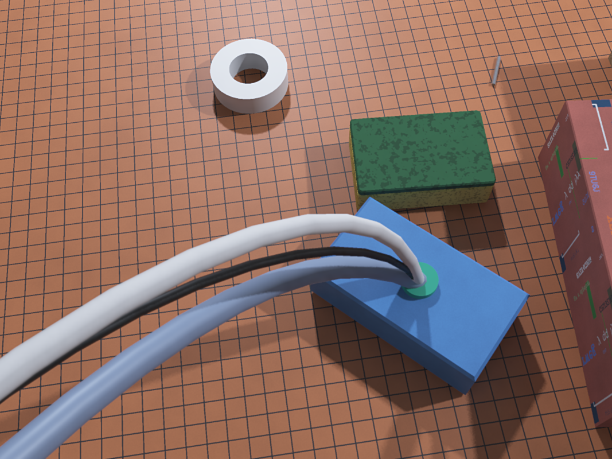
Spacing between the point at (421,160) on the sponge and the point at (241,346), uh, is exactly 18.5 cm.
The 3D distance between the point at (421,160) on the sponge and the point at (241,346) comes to 18.5 cm.
